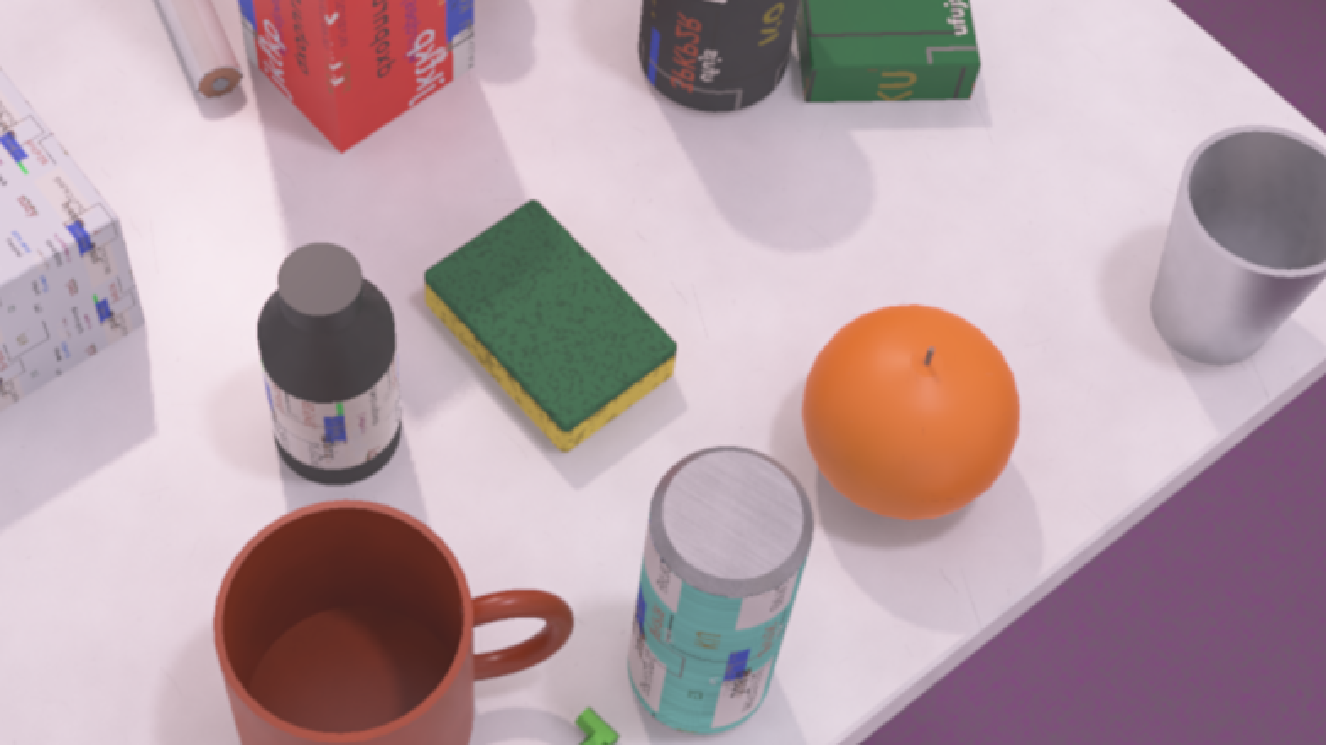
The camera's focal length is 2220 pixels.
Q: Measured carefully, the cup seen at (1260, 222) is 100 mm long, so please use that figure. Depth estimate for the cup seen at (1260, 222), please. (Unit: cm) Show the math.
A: Actual size ~ 10.0 cm (given)
Edge pixels: (1155, 325), (1322, 148)
Size in pixels = sqrt((1322 - 1155)**2 + (325 - 148)**2) = 243 px
Distance = focal length * actual size / size in pixels = 2220 * 10.0 / 243 = 91.4 cm
